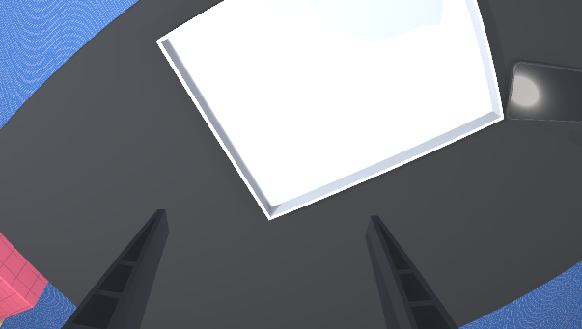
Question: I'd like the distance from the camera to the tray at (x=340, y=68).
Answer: 34.8 cm

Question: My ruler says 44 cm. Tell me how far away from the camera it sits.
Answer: 44 cm

